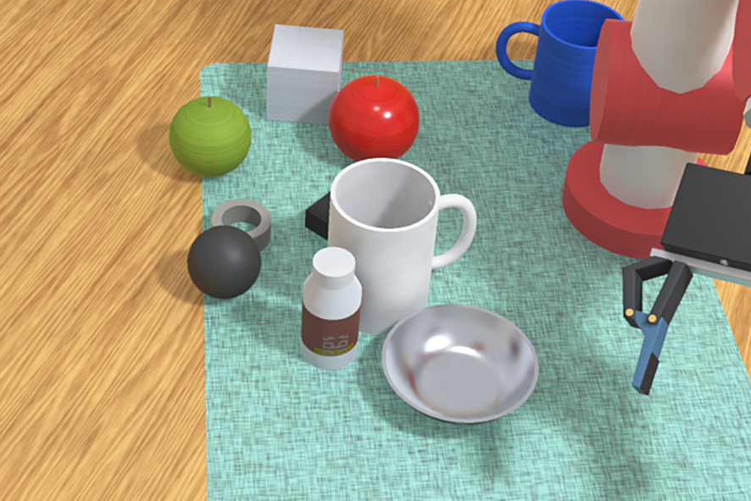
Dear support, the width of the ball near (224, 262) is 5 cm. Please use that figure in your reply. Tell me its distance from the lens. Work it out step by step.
Actual size ~ 5.0 cm (your figure)
Edge pixels: (198, 288), (250, 235)
Size in the image = sqrt((250 - 198)**2 + (288 - 235)**2) = 74 px
Focal length ~ 1470 px
Distance from the camera = focal length * actual size / size in the image = 1470 * 5.0 / 74 = 99.3 cm
